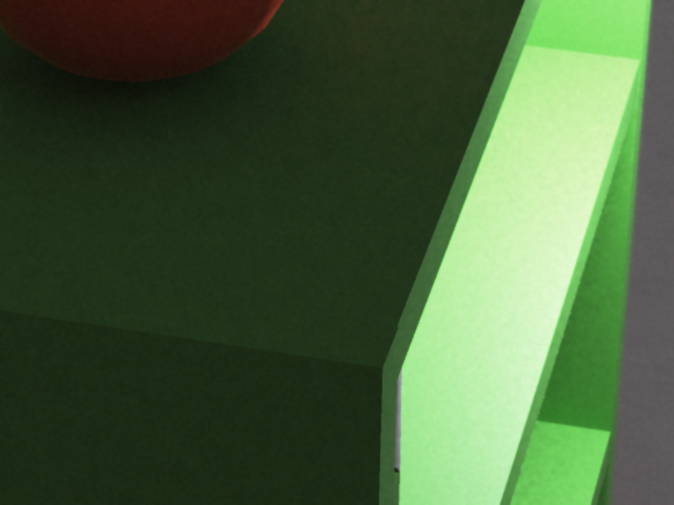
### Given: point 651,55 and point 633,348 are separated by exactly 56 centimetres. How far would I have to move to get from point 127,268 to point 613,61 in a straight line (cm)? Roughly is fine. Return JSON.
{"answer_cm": 41}

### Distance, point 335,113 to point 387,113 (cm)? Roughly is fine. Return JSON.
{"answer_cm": 1}

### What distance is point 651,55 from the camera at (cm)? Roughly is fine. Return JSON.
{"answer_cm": 331}

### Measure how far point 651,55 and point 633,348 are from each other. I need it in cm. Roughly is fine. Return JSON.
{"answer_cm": 56}

